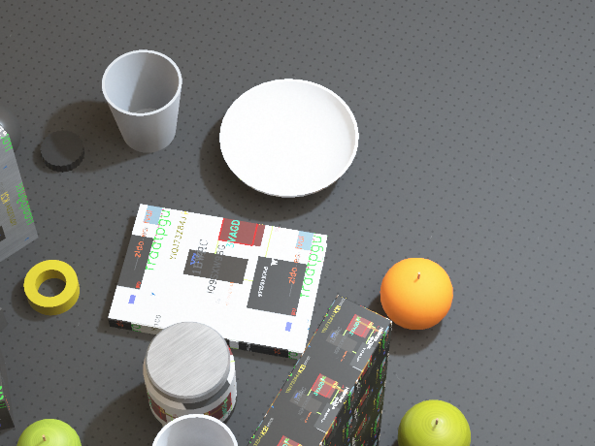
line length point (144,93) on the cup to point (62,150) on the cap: 0.11 meters
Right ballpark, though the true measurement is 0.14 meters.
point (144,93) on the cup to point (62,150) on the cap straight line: 0.14 meters
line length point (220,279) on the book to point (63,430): 0.3 meters
